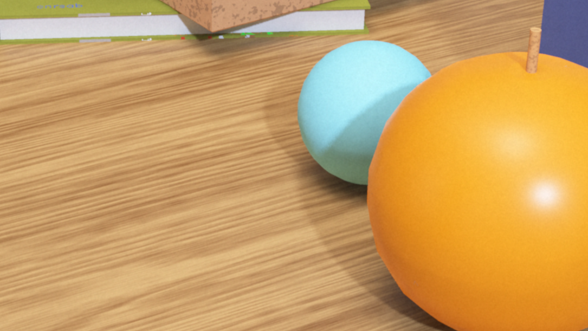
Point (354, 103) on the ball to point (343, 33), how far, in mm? 118 mm
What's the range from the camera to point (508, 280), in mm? 335 mm
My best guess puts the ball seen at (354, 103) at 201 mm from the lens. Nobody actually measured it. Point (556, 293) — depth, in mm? 336 mm
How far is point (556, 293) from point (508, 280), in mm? 11 mm
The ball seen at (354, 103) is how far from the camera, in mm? 409 mm
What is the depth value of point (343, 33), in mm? 523 mm
